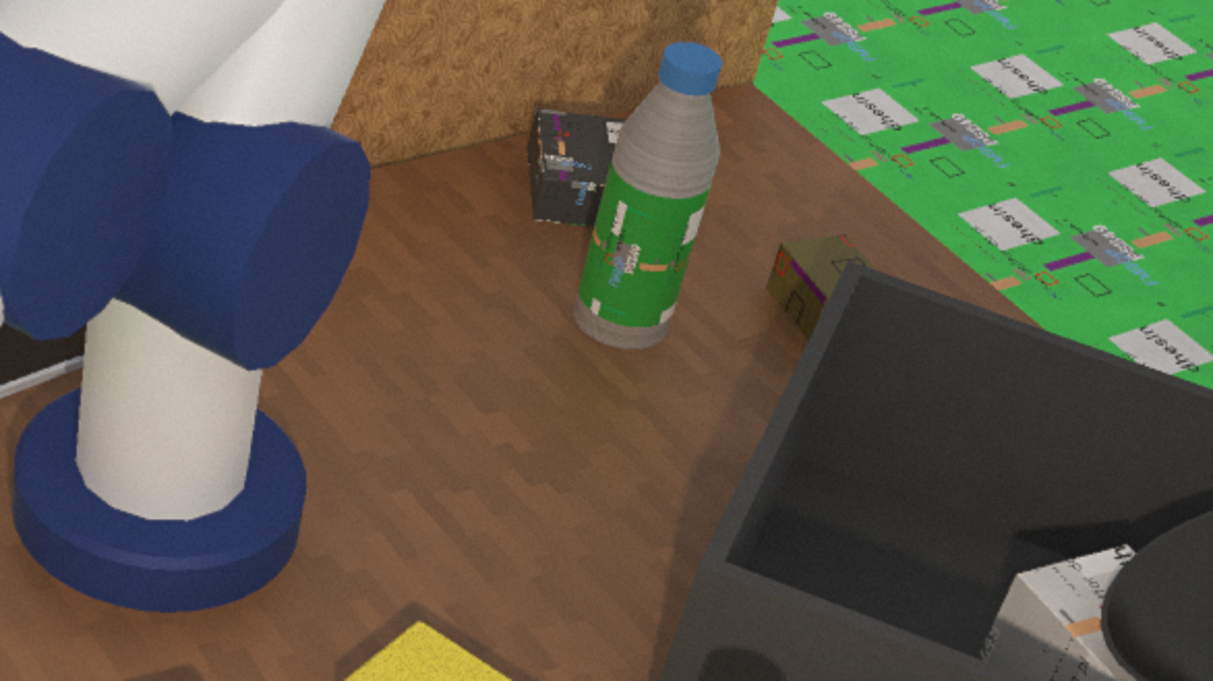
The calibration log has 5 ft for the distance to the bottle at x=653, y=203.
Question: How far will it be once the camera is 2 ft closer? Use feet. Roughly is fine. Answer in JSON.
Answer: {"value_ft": 3}

